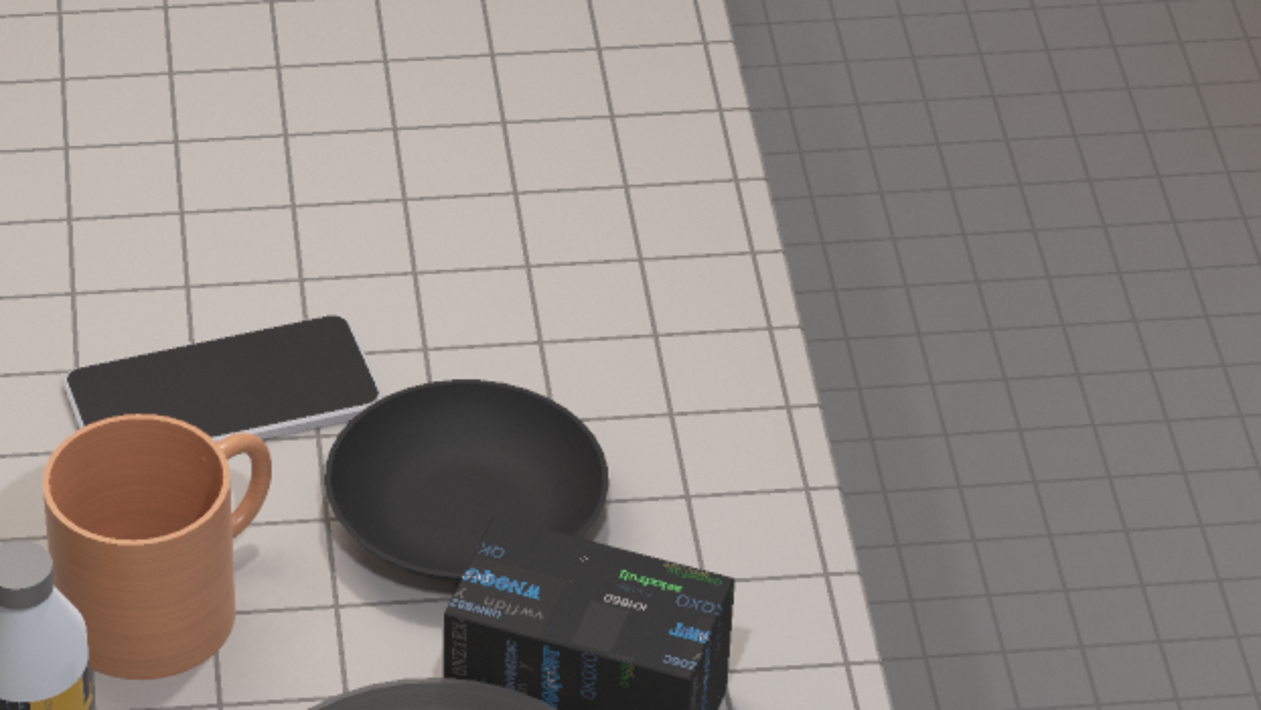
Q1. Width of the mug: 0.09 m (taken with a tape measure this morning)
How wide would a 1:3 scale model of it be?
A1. 0.03 m

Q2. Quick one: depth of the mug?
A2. about 1.94 m

